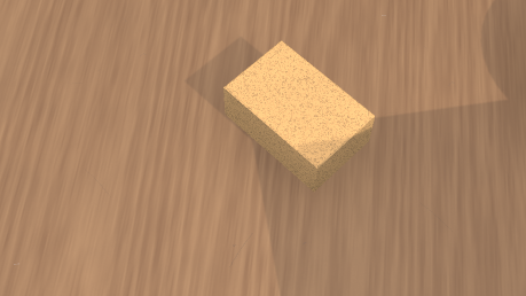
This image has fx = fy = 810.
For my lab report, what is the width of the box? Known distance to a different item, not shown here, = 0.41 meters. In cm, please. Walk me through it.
Depth ≈ 46.2 cm
Opposite edges: (266, 148), (327, 78)
Apparent size = sqrt((327 - 266)^2 + (148 - 78)^2) = 93 px
True size = depth * apparent size / focal length = 46.2 * 93 / 810 = 5.3 cm
